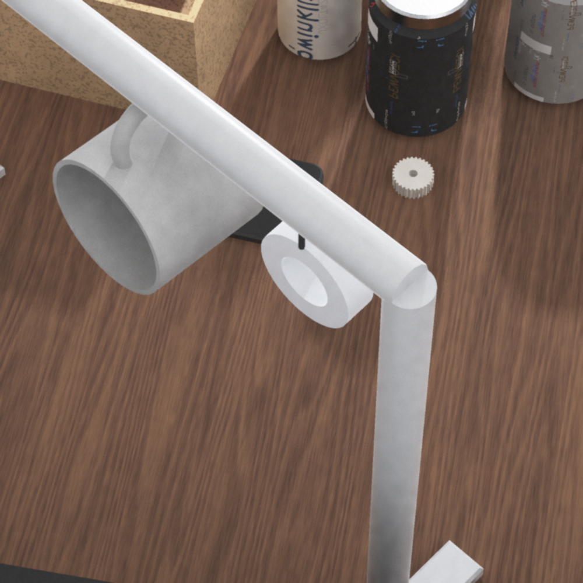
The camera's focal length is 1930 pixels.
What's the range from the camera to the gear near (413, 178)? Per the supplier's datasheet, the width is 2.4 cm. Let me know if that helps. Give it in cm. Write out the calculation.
Real span = 2.4 cm (your figure)
Edges: (392, 177), (433, 177)
Span in the image = 433 - 392 = 41 px
Distance = focal length × real span / span in the image = 1930 × 2.4 / 41 = 113.0 cm
